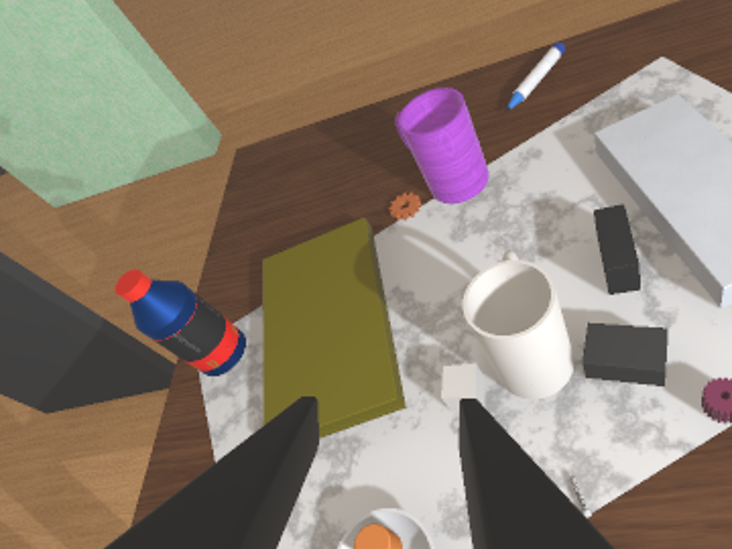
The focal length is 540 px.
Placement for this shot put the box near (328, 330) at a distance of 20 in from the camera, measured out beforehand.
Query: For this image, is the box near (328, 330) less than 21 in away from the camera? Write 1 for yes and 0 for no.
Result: 1
